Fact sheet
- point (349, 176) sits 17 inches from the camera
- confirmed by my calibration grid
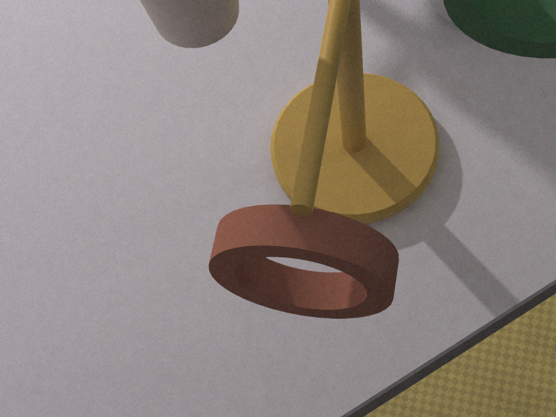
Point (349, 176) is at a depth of 17 inches.
